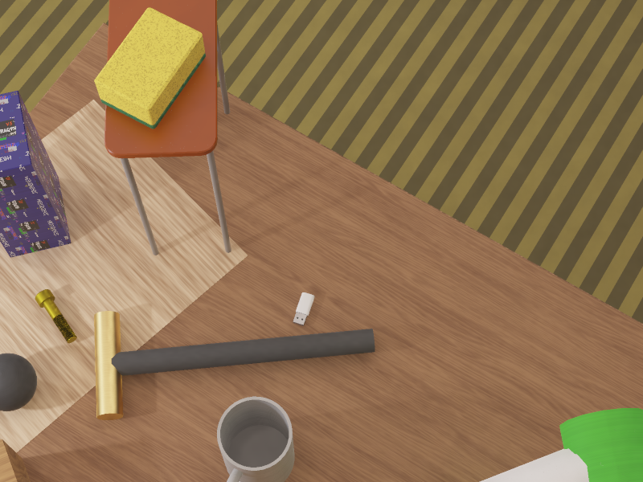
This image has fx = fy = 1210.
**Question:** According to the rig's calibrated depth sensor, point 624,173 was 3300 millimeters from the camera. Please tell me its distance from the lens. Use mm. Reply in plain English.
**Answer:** The camera depth at point 624,173 is 3300 millimeters.

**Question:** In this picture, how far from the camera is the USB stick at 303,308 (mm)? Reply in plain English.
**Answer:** Seen from the camera, the USB stick at 303,308 lies at a depth of 1786 millimeters.

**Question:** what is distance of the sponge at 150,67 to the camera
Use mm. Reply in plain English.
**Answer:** Measured from the camera, the sponge at 150,67 is 1448 millimeters away.

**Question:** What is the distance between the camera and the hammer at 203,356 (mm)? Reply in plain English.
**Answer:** Along the camera's viewing axis, the hammer at 203,356 is 1731 millimeters out.

